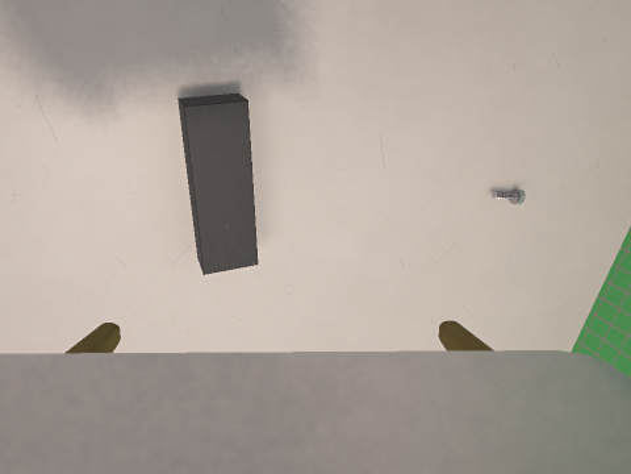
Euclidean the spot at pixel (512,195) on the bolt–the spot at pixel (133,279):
279 mm
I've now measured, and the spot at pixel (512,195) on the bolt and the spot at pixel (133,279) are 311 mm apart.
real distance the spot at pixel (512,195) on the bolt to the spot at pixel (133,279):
311 mm
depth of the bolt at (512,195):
421 mm
